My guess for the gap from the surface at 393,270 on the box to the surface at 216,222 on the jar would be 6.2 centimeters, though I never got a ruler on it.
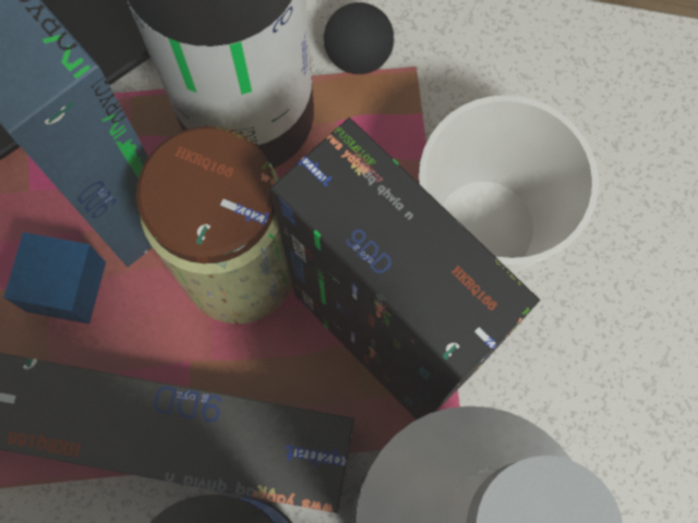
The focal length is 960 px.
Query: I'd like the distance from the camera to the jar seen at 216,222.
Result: 38.5 centimeters
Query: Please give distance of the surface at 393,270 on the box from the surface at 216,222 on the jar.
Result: 8.6 centimeters
